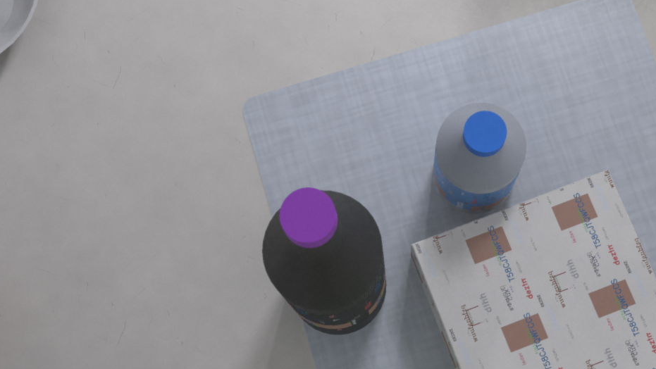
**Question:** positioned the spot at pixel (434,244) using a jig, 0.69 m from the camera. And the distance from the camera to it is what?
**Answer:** 0.69 m

